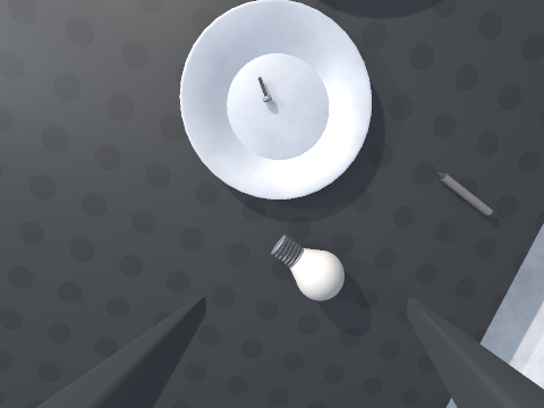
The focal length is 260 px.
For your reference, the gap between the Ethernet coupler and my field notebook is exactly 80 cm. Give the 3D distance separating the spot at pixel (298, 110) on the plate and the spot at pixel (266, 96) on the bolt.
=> 3.6 cm
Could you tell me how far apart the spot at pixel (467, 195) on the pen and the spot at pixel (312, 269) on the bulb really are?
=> 19.8 cm
